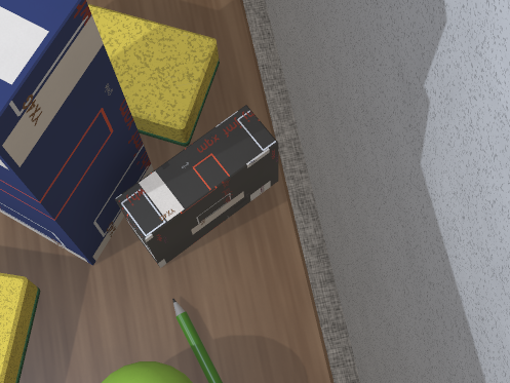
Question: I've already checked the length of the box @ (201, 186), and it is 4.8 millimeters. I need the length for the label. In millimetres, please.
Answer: 4.8 millimeters can't be right. It looks like about 93 millimeters.

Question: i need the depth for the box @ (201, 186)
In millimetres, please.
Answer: Approx. 492 millimeters

